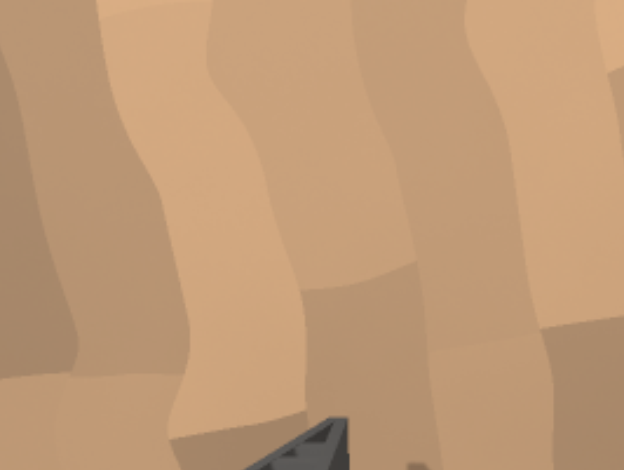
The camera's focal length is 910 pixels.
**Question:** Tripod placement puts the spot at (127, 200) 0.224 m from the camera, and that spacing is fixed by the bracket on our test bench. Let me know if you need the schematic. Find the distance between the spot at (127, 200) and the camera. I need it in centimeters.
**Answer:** 22.4 cm.

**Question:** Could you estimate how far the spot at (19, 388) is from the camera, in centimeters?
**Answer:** 23.6 cm.

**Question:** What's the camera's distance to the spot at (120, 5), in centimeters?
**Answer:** 21.7 cm.

